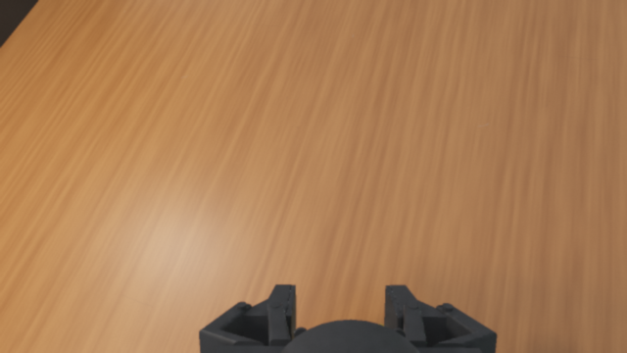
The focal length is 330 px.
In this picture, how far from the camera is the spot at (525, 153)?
269 millimeters
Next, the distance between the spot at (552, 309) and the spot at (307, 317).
167 millimeters
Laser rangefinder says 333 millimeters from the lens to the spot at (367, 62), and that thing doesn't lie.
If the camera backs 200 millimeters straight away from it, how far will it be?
533 millimeters
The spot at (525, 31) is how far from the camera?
315 millimeters
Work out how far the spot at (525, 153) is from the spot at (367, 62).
164 millimeters
